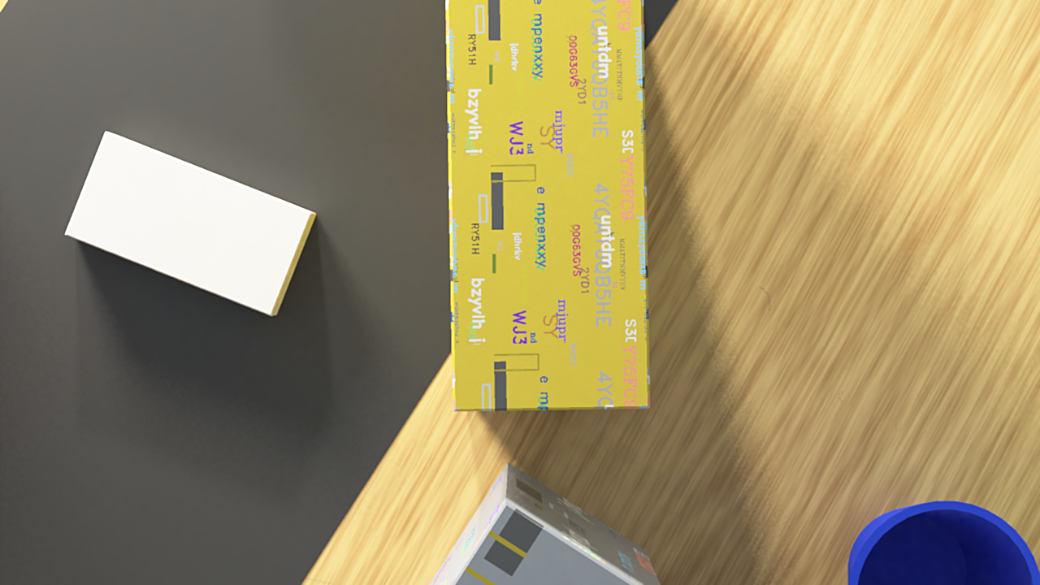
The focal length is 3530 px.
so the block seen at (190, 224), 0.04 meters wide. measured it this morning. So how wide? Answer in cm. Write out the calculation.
True span ≈ 4.0 cm, as given
No estimate is needed, so the answer is 4.0 cm.
